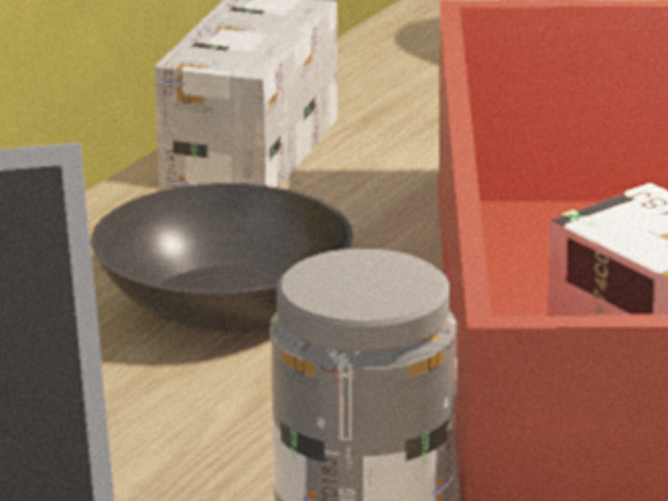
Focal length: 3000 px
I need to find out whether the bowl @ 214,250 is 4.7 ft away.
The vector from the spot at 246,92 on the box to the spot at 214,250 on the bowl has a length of 0.3 ft.
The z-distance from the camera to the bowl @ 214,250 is 5.3 ft.
